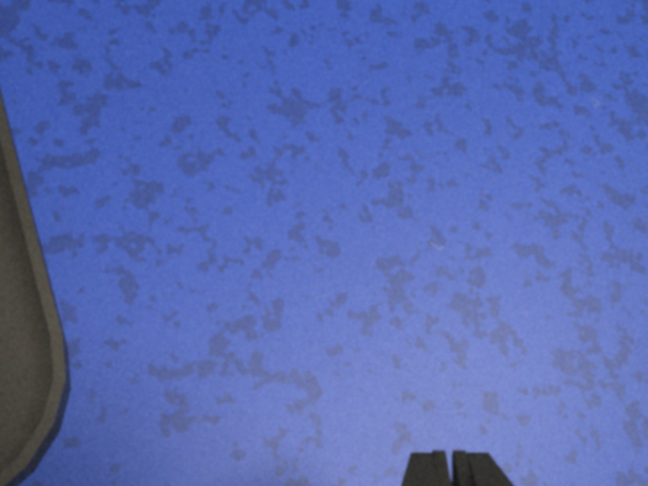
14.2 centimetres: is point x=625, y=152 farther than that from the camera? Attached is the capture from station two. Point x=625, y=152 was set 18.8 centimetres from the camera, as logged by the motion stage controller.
Yes.
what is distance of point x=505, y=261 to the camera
That's 16.8 centimetres.
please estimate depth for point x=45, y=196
15.3 centimetres from the camera.
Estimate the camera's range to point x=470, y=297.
The depth is 16.3 centimetres.
